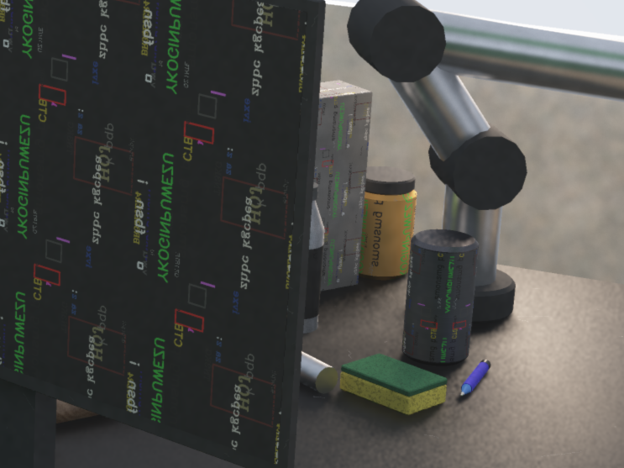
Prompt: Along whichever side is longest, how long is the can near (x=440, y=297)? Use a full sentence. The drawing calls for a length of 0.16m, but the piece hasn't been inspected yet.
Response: The overall length of the can near (x=440, y=297) works out to 0.13m.

